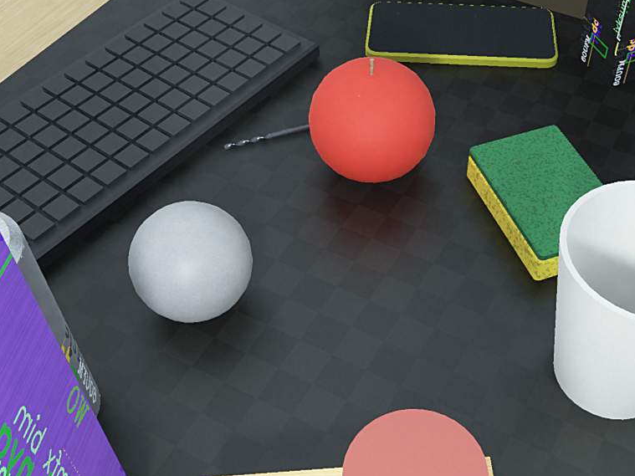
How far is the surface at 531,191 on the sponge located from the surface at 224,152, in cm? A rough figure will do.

21 centimeters

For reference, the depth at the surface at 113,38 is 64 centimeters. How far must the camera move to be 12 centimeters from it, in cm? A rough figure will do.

52 centimeters

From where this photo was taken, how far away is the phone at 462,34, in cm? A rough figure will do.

63 centimeters

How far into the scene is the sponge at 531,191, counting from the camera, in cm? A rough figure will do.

50 centimeters

